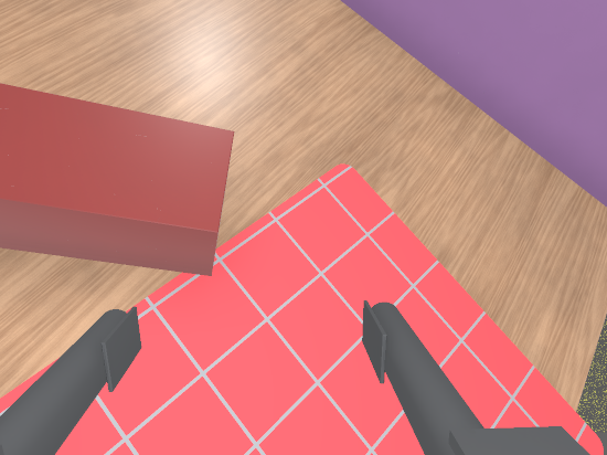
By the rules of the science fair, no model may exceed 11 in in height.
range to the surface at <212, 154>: 6.8 in
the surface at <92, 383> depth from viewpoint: 3.5 in
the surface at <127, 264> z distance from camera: 8.4 in
